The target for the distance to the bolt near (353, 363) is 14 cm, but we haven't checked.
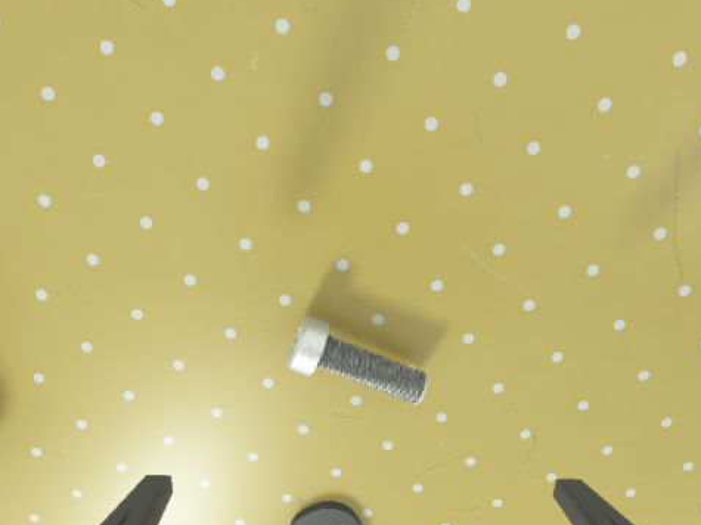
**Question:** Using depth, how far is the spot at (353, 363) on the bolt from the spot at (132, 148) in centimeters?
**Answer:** Straight line: 8.3 cm.

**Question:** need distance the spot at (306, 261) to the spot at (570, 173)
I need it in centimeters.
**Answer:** Around 7.5 cm, point to point.

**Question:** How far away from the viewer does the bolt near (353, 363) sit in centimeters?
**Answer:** About 11.4 cm.

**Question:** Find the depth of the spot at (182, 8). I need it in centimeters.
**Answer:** About 10 cm from the camera.

